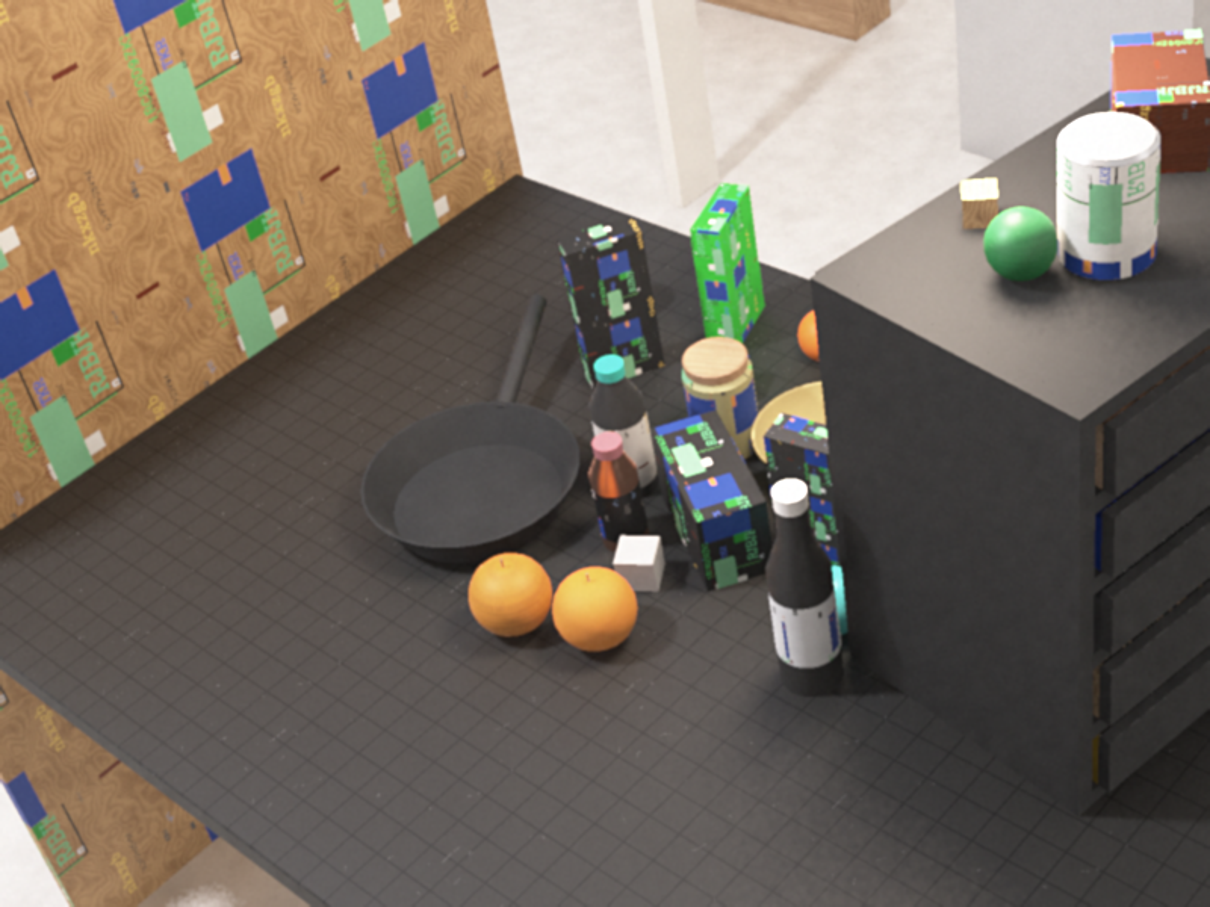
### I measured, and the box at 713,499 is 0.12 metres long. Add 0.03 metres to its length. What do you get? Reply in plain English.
It works out to 0.15 metres.

